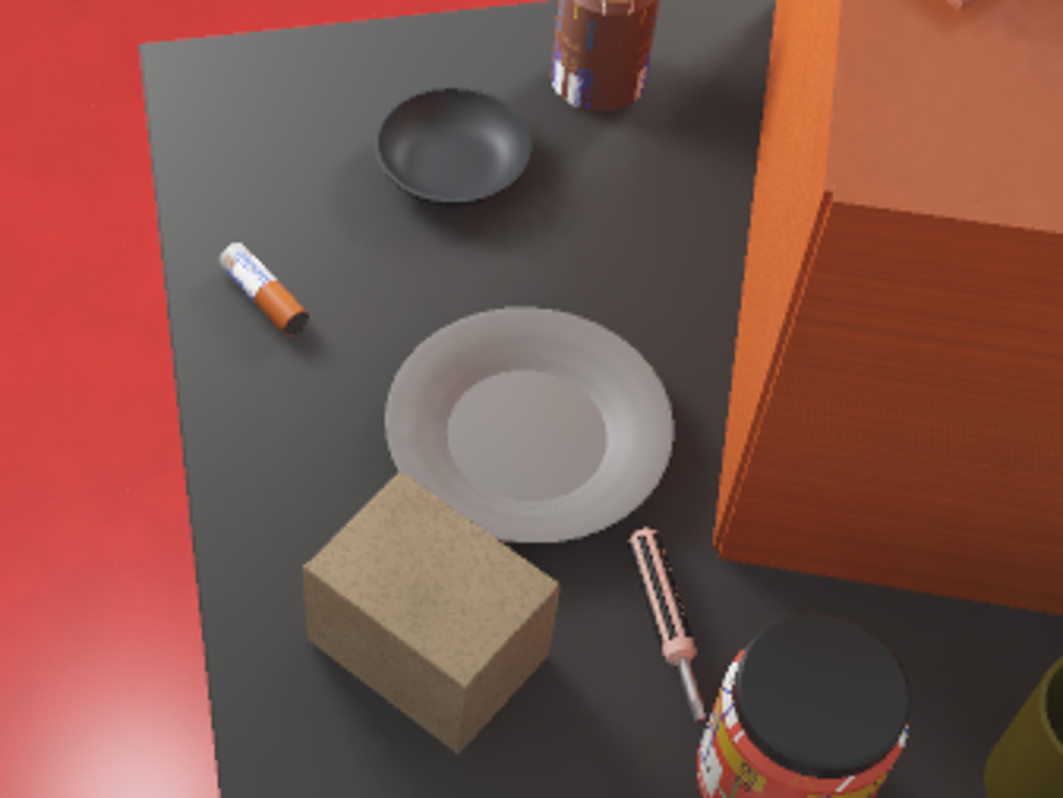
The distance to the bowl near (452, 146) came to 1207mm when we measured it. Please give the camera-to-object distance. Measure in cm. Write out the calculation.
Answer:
Depth = 120.7 cm (from the question)
So the depth is 120.7 cm.
